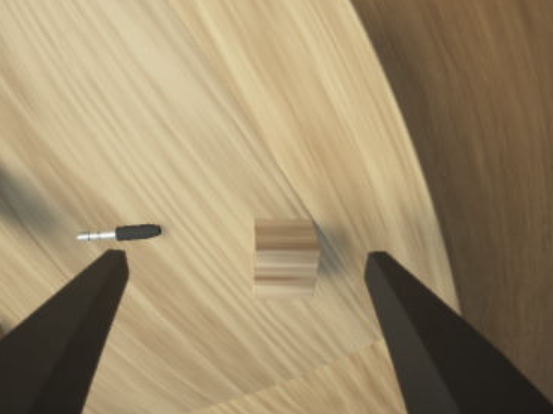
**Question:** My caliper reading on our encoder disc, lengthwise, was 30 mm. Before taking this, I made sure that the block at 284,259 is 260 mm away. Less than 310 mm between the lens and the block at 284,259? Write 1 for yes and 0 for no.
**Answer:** 1

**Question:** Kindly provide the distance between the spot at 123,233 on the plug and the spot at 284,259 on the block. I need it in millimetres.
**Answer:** 133

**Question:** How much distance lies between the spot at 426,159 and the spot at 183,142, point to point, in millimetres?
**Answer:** 1206

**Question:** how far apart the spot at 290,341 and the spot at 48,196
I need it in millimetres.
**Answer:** 276

